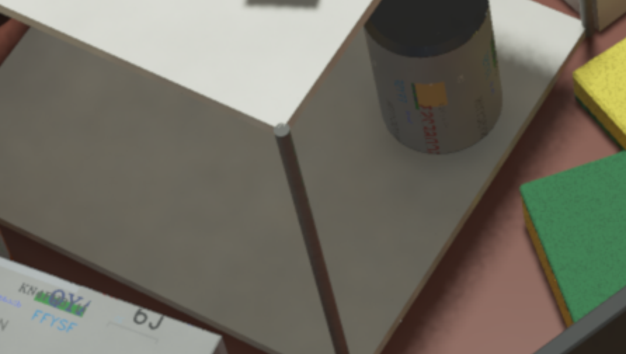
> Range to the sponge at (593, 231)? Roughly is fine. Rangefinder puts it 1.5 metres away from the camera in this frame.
1.5 metres
